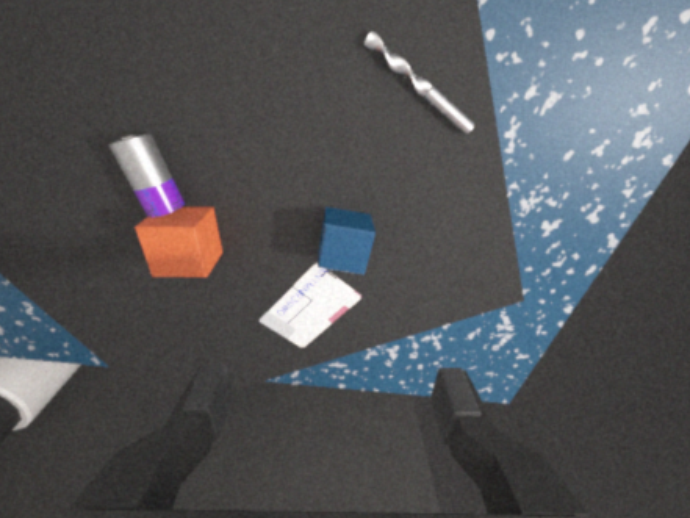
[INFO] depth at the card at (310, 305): 29 cm.
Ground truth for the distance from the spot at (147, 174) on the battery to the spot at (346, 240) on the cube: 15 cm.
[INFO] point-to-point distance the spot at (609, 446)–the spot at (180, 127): 282 cm.
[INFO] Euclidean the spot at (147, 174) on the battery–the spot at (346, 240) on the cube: 15 cm.
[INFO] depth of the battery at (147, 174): 22 cm.
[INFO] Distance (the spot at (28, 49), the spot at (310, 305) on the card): 28 cm.
